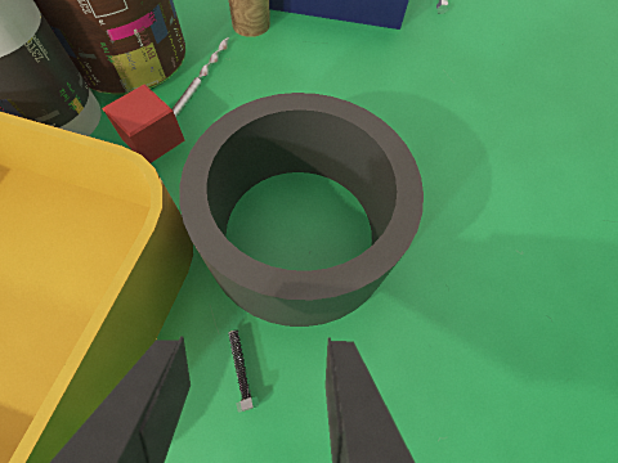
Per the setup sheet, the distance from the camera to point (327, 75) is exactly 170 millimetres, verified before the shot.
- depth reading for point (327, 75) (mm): 170
